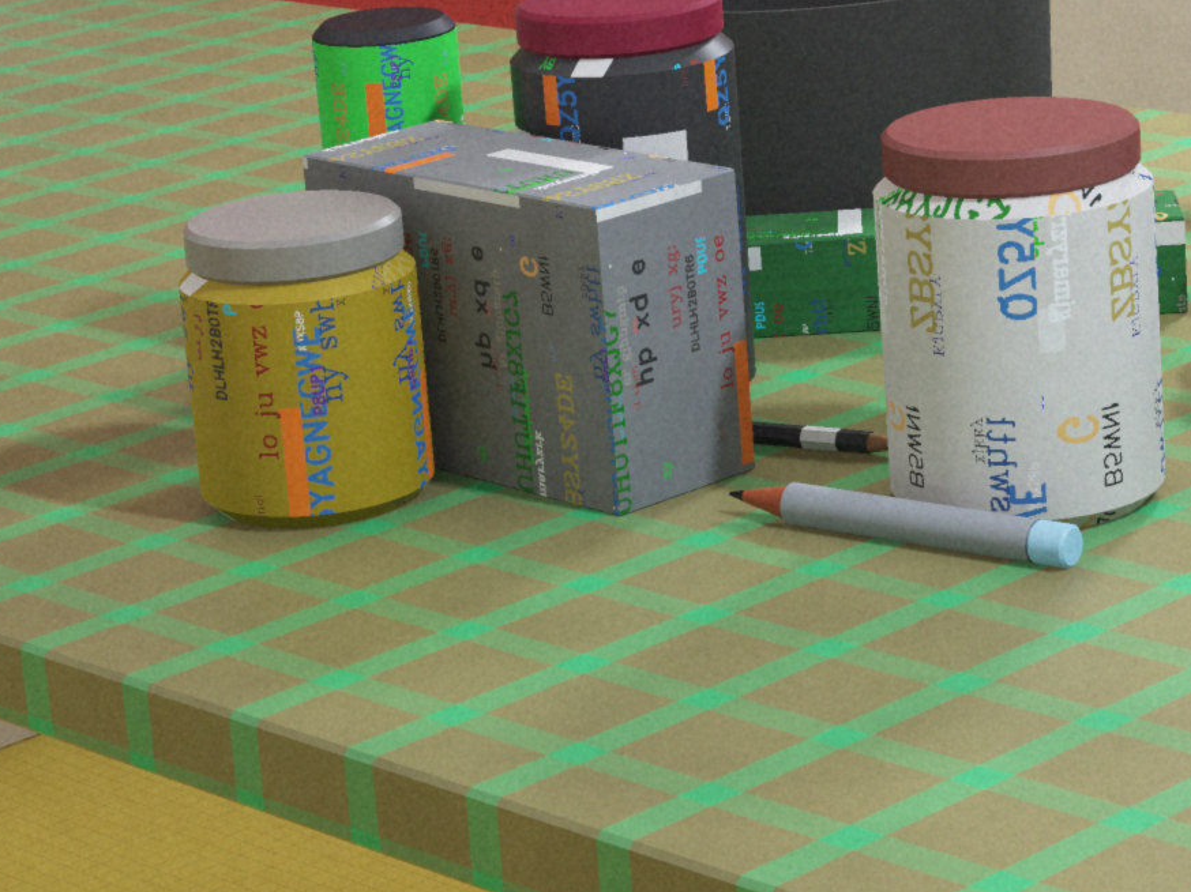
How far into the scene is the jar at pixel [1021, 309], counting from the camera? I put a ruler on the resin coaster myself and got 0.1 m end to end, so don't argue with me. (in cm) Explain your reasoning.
Actual span ≈ 13.7 cm
Edges: (1009, 98), (1027, 516)
Span in pixels = sqrt((1027 - 1009)^2 + (516 - 98)^2) = 418 px
Focal length ≈ 4080 px
Distance from the camera = focal length * actual span / span in pixels = 4080 * 13.7 / 418 = 133.7 cm
